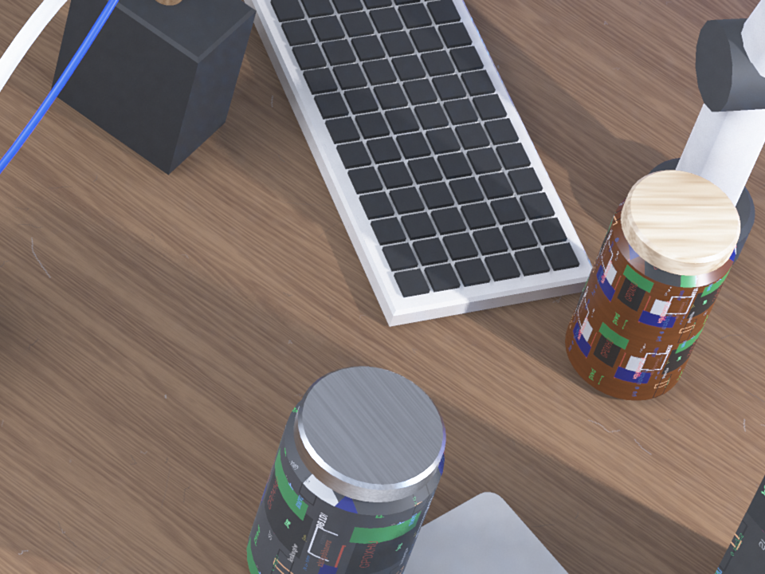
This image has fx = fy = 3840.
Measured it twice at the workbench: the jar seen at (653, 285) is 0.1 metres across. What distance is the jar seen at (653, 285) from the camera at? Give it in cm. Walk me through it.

True size ≈ 10.0 cm (as stated)
Opposite edges: (596, 259), (710, 311)
Apparent size = √((710 − 596)² + (311 − 259)²) = 125 px
Distance from the camera = focal length × true size ÷ apparent size = 3840 × 10.0 ÷ 125 = 307.2 cm
